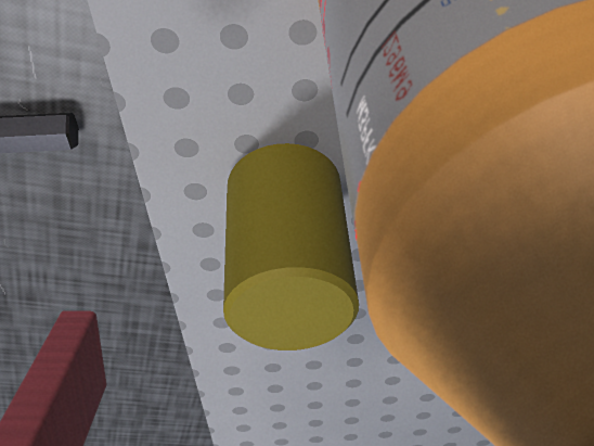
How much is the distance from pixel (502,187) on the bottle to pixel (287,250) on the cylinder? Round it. 8 cm
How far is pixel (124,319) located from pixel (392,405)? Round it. 12 cm
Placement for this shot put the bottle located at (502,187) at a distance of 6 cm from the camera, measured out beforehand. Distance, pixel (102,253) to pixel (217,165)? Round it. 5 cm
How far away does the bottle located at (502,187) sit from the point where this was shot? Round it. 6 cm
